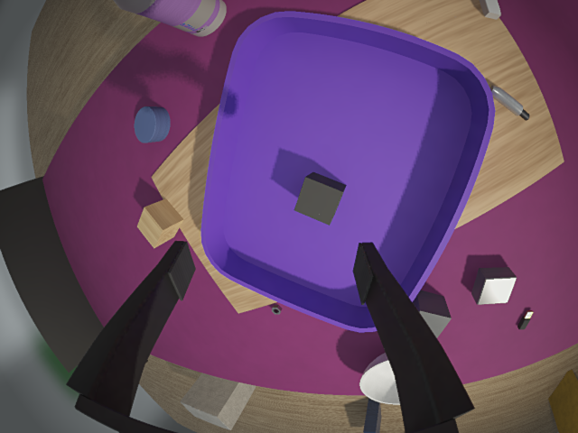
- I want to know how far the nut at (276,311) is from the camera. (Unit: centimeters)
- About 32.7 cm
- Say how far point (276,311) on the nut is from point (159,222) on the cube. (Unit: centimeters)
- About 20.8 cm
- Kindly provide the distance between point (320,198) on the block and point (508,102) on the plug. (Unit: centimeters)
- About 22.1 cm
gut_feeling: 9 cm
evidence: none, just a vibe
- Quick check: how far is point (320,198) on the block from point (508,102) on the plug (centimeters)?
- About 22.1 cm
